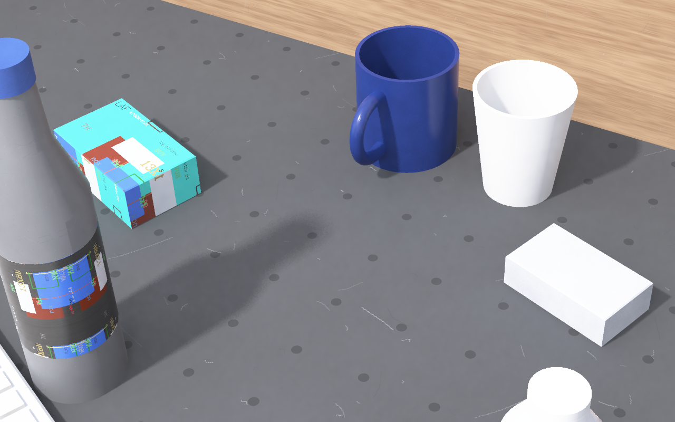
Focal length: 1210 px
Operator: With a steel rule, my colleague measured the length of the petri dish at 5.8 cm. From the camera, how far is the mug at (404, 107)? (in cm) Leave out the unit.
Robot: 85.2
